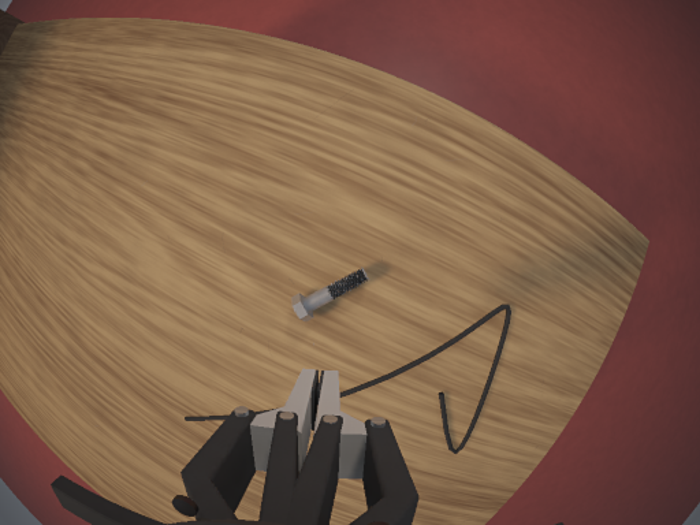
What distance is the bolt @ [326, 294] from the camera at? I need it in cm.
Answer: 22.3 centimeters.
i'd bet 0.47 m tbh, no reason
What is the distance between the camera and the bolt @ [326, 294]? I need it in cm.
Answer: 22.3 centimeters.
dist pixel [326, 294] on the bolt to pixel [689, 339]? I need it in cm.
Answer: 204.4 centimeters.
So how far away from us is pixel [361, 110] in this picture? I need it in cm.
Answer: 22.7 centimeters.
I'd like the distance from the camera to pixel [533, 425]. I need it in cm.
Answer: 23.9 centimeters.
